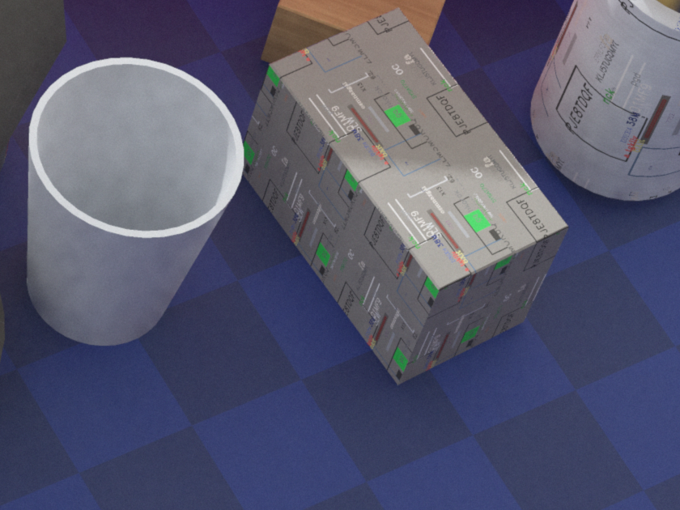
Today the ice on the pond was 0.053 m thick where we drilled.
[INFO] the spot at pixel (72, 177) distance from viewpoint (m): 1.41
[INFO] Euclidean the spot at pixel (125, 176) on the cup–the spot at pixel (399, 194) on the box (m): 0.12
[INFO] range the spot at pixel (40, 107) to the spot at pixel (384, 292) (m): 0.17
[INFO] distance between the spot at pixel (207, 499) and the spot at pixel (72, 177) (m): 0.14
